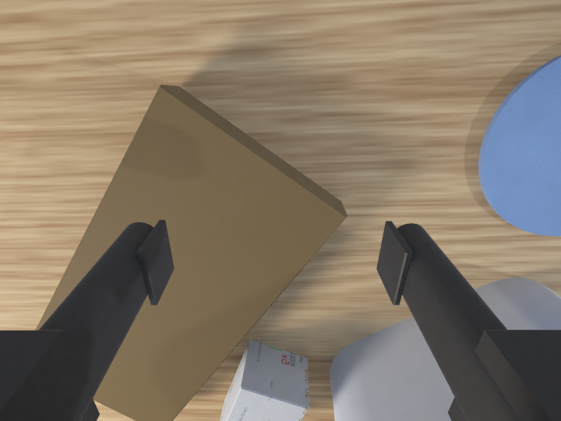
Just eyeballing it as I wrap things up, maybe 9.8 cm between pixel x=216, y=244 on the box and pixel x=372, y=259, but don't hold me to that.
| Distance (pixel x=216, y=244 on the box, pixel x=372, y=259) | 9.4 cm |
